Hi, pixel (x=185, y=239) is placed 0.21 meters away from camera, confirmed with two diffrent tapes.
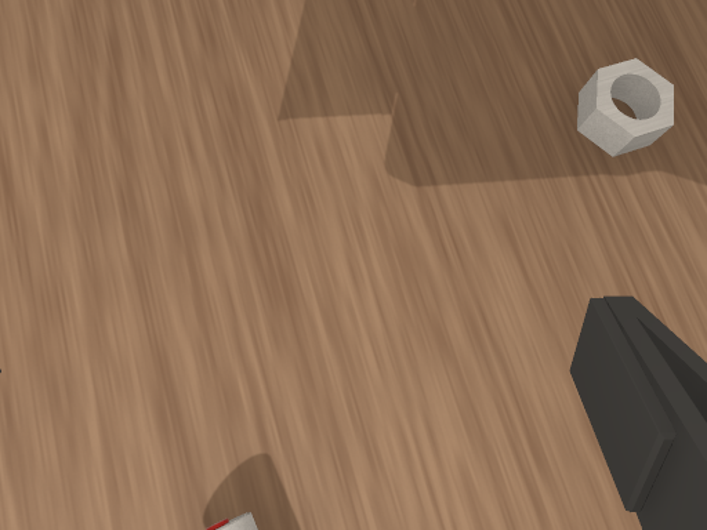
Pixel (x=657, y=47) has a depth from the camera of 0.258 meters.
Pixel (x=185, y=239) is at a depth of 0.21 meters.
